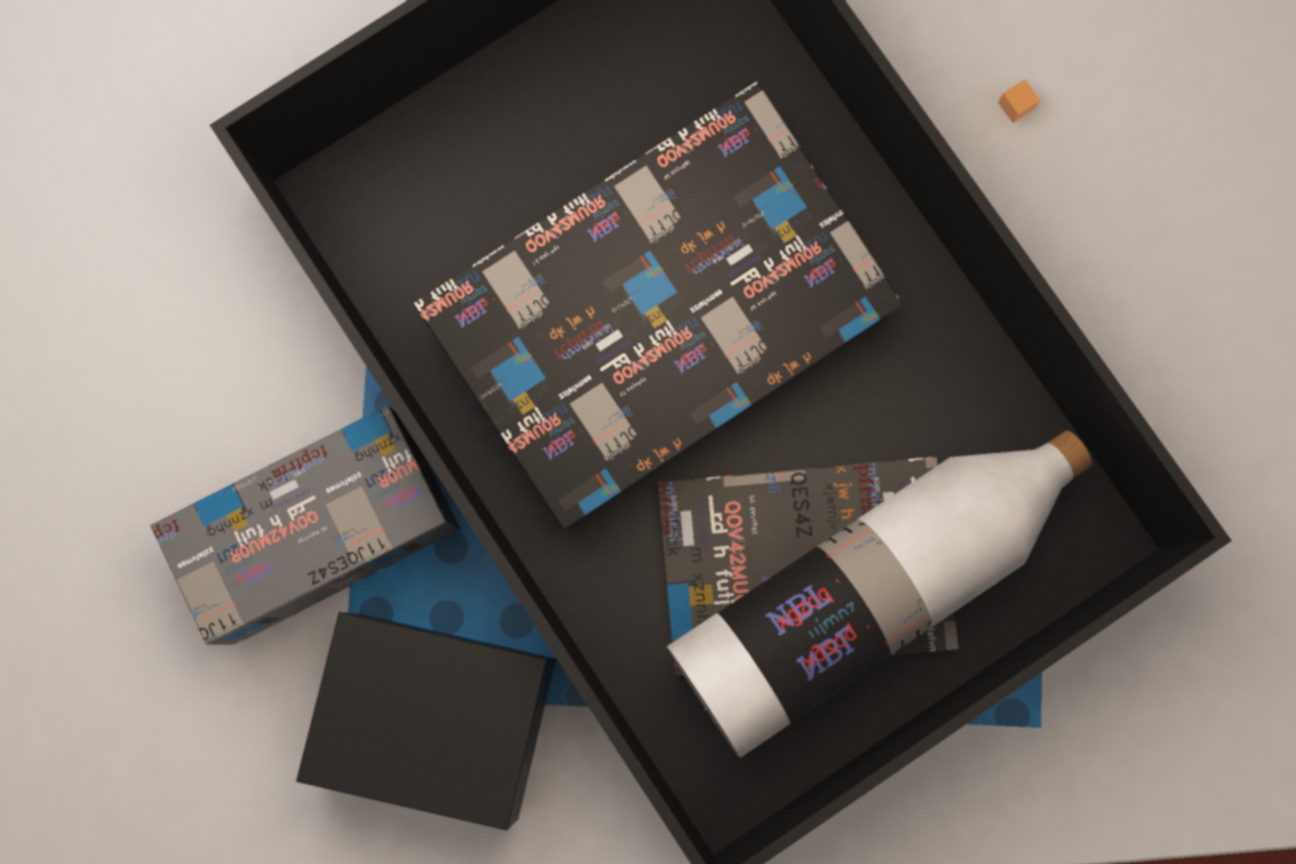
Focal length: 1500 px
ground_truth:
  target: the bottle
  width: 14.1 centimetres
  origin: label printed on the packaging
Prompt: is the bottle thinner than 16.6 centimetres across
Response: Yes

